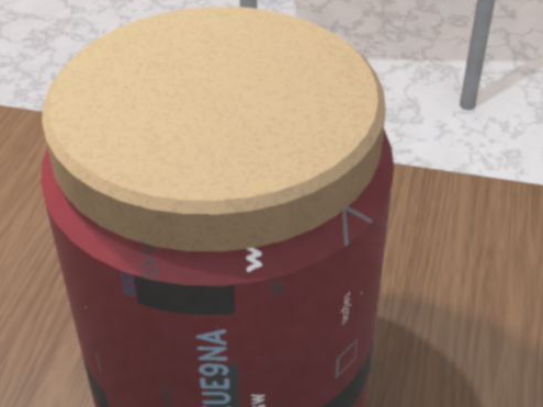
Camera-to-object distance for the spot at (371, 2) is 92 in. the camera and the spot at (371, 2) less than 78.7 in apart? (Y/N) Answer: N
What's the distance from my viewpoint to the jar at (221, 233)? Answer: Along the camera's viewing axis, the jar at (221, 233) is 9.5 in out.
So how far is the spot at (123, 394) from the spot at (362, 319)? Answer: Measured in 3D, the distance from the spot at (123, 394) to the spot at (362, 319) is 3.4 in.
